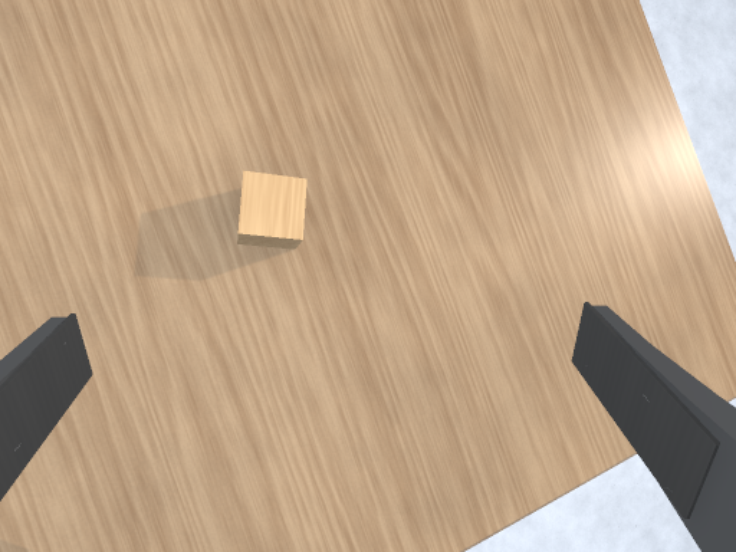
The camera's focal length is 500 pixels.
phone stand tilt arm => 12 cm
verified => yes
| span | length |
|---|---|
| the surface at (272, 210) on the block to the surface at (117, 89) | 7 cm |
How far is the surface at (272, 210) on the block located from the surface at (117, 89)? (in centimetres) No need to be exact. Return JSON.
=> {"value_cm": 7}
